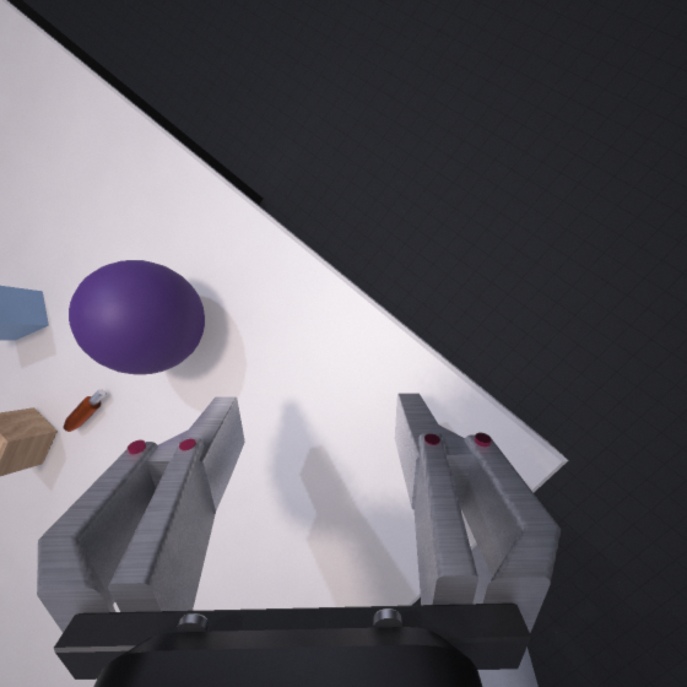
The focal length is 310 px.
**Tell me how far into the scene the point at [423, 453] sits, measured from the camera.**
0.088 metres

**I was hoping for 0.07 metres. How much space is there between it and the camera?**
0.088 metres

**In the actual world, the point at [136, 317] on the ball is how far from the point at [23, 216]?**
0.196 metres

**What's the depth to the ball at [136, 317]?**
0.133 metres

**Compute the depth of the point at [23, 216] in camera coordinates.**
0.231 metres

